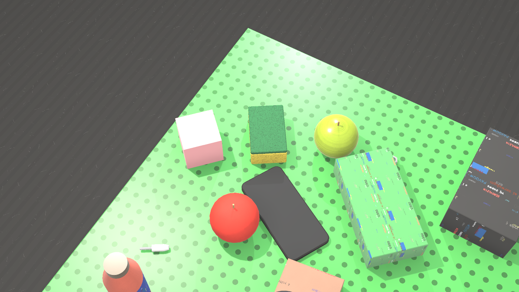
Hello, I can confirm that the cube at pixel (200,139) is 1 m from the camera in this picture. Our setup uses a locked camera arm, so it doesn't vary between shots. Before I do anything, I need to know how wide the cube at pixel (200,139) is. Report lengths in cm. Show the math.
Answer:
Distance from the camera = 100.0 cm (given)
Edges: (181, 143), (219, 134)
Span in the image = sqrt((219 - 181)^2 + (143 - 134)^2) = 39 px
Focal length: about 660 px
Physical span = distance from the camera * span in the image / focal length = 100.0 * 39 / 660 = 5.9 cm
